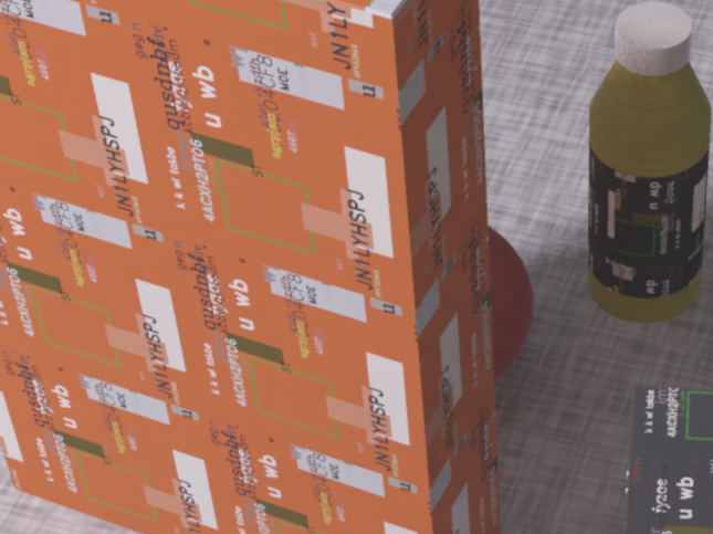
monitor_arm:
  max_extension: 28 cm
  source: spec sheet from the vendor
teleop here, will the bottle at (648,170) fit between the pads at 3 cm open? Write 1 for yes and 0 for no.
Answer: 0
